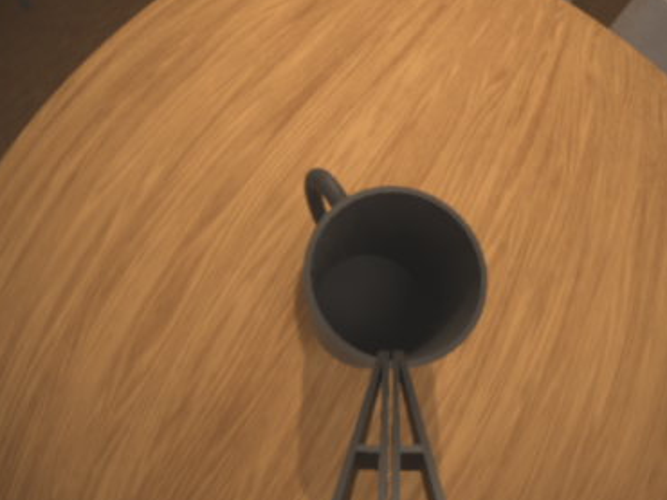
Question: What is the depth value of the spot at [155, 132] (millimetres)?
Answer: 279 mm

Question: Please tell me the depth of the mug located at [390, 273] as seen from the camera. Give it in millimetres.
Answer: 247 mm

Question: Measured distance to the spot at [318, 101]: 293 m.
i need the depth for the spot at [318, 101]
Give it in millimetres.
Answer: That 293 m doesn't fit this picture. I'd estimate 293 mm.

